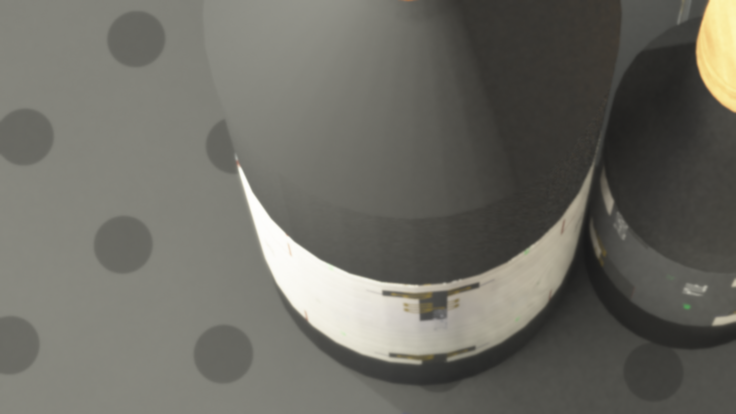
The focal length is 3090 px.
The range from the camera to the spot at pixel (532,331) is 85.6 cm.
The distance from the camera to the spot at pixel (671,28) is 74.2 cm.
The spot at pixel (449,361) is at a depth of 82.8 cm.
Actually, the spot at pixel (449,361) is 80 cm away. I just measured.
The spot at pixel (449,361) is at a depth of 80 cm.
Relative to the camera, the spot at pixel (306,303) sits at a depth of 77.2 cm.
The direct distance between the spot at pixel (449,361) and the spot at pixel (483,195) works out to 19 cm.
